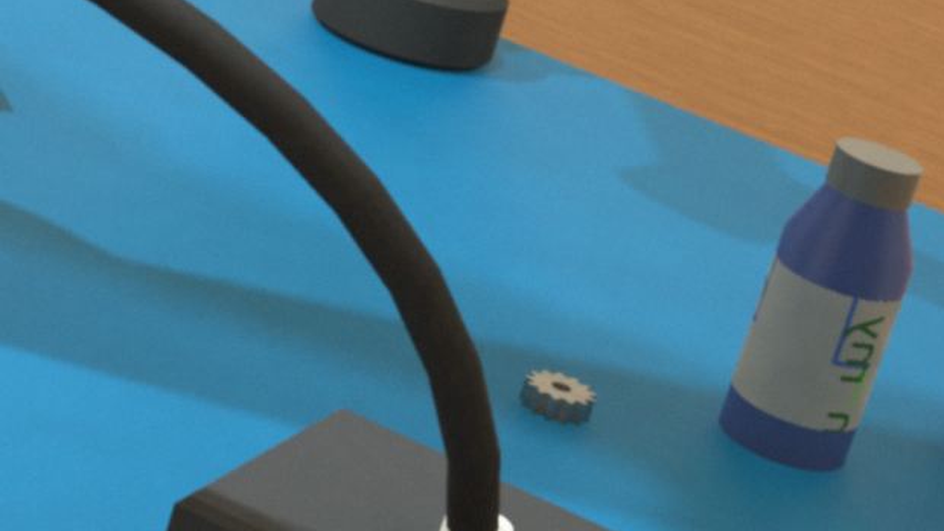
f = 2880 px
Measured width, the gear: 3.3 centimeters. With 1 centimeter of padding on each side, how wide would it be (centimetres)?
5.3 centimeters
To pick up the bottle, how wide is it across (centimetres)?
6.2 centimeters
